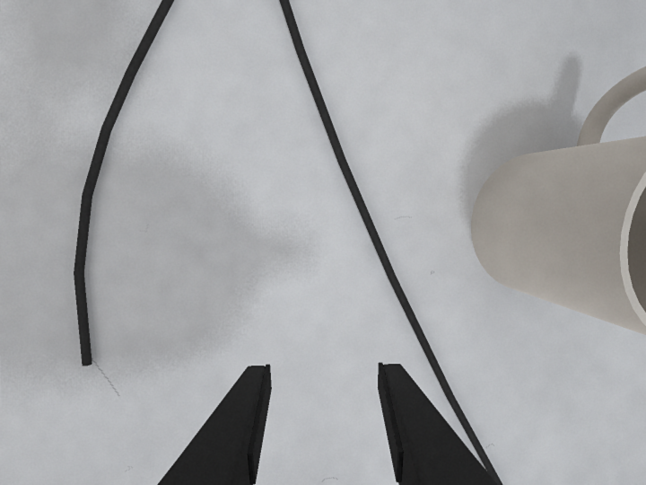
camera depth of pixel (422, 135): 21.8 centimetres
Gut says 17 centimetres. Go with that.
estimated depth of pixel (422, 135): 21.8 centimetres
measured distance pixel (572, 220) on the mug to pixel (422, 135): 8.8 centimetres
